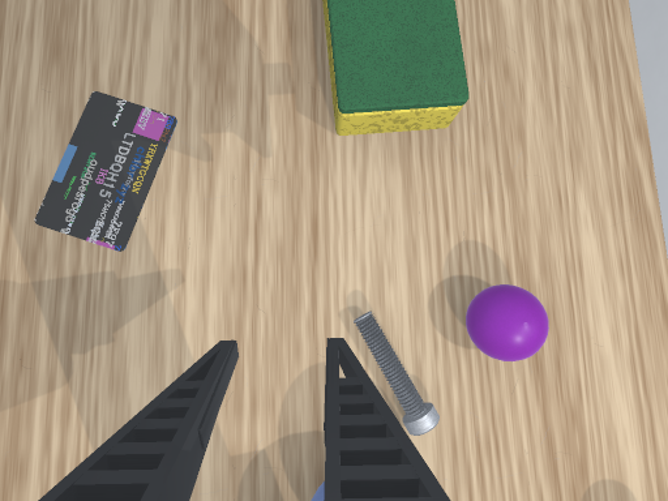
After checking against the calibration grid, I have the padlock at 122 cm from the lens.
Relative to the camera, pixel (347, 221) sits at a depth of 23 cm.
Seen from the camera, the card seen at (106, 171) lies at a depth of 22 cm.
